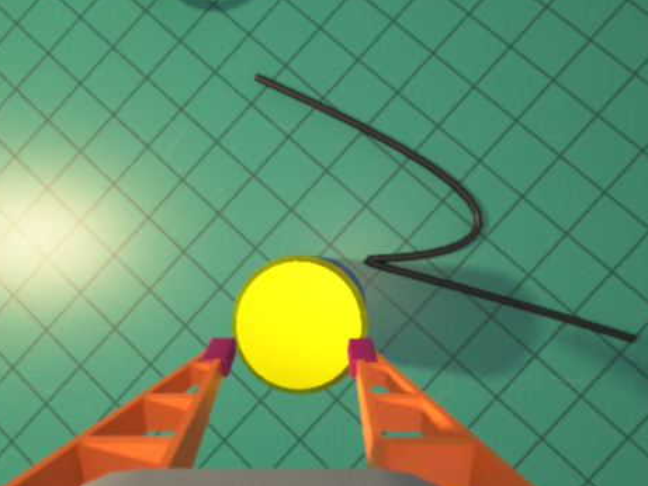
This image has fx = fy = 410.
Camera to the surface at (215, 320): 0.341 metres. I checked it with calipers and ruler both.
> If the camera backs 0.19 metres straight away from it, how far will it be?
0.531 metres
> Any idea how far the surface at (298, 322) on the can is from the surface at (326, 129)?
roughly 0.181 metres
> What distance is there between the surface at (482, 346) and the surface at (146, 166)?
roughly 0.312 metres
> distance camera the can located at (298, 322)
roughly 0.223 metres
